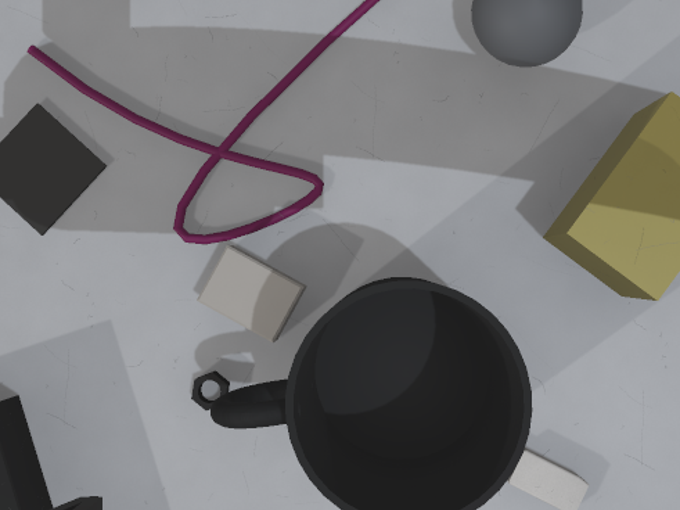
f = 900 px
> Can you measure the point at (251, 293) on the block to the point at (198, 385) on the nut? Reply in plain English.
I'd say 0.053m.
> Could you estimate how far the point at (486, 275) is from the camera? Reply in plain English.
Estimated at 0.44m.
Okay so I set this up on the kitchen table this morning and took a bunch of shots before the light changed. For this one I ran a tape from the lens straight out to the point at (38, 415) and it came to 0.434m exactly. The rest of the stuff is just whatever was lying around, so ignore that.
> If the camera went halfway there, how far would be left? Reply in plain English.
That comes to 0.217m.
